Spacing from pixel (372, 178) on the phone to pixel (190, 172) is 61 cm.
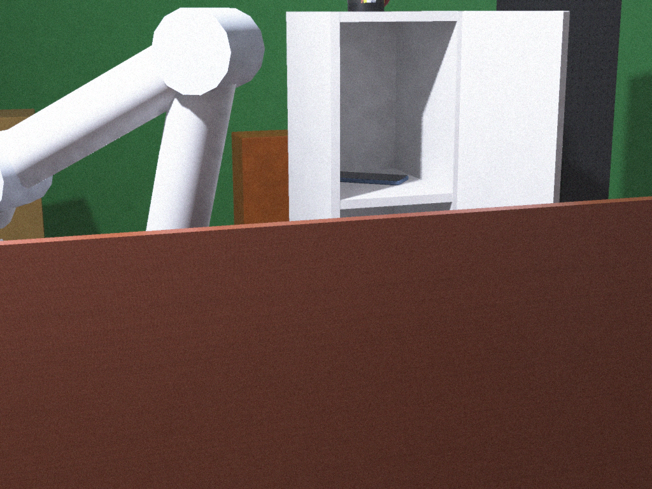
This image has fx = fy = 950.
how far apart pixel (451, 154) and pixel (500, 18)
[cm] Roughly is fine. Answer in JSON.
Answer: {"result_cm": 25}
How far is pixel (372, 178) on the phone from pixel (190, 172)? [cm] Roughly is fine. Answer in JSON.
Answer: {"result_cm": 61}
